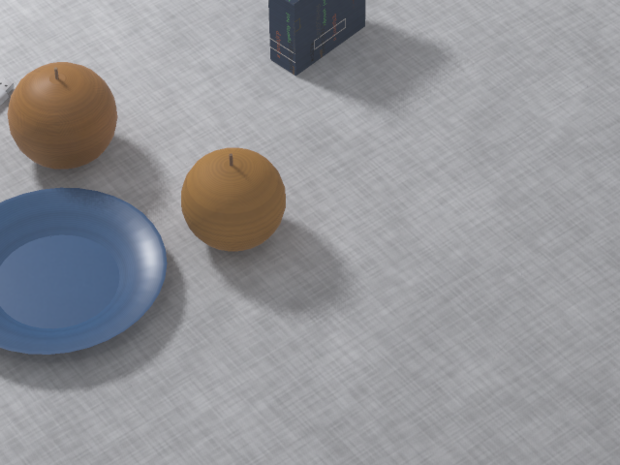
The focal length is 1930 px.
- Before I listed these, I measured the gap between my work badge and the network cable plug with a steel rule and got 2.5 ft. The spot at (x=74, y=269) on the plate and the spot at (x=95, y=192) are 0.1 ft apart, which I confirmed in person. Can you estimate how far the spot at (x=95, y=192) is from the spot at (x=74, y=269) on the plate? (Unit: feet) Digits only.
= 0.1
